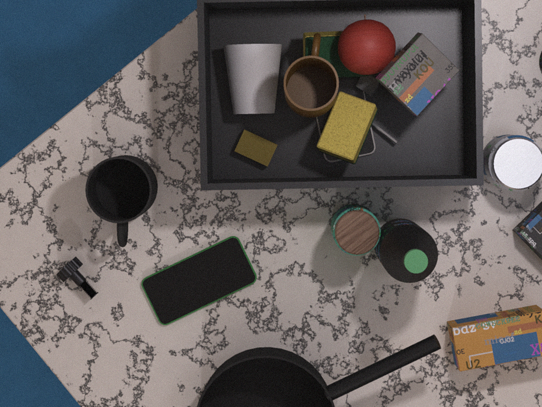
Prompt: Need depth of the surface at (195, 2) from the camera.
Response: 10.4 ft.

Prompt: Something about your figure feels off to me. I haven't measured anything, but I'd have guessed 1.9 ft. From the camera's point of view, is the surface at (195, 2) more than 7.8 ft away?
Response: Yes.

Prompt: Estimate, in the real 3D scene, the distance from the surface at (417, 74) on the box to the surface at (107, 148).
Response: 1.5 ft.

